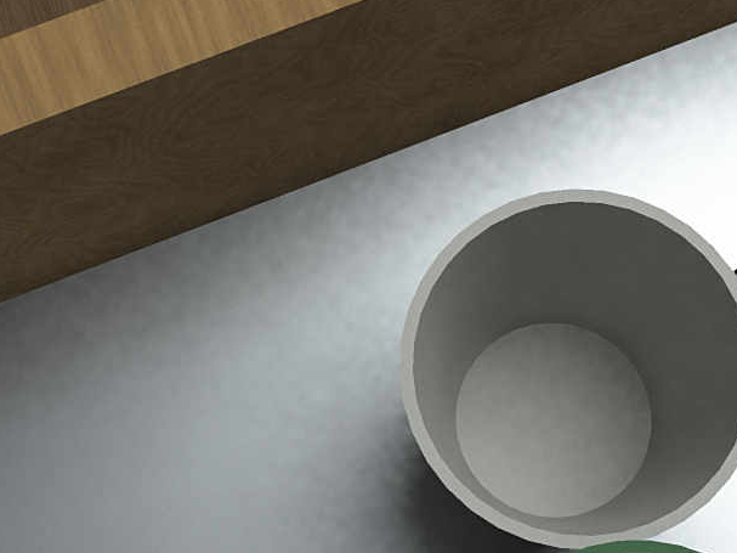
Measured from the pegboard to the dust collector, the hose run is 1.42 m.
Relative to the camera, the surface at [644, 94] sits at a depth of 0.56 m.
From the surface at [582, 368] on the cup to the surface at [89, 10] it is 0.18 m.
